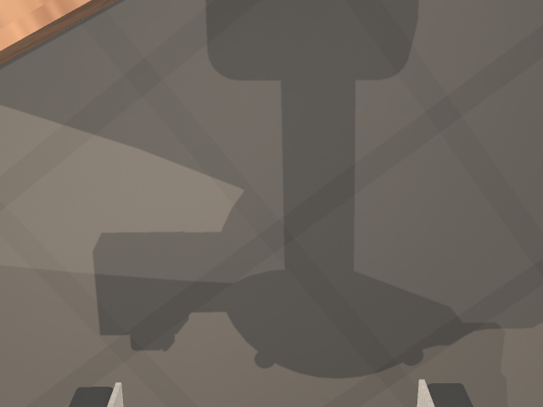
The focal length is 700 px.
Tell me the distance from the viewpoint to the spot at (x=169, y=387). ~18.6 cm
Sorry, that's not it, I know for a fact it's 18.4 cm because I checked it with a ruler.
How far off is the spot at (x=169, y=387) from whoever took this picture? 18.4 cm
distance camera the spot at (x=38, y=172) ~16.5 cm
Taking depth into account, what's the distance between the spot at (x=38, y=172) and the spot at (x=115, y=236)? ~2.3 cm
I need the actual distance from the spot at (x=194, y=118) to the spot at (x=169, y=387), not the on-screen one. ~7.3 cm
